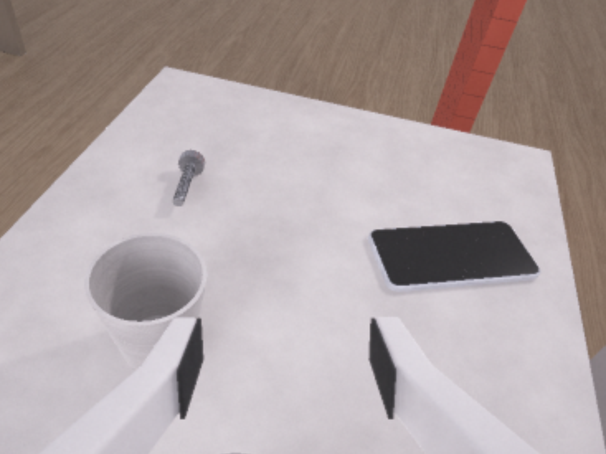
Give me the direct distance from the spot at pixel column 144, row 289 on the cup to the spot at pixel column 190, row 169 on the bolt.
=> approx. 17.9 cm
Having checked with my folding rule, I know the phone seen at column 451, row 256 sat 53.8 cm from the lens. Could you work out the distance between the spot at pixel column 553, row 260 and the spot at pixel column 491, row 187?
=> approx. 12.7 cm
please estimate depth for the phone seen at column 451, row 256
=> 53.8 cm
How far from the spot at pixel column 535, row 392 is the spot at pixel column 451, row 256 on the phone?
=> approx. 15.6 cm
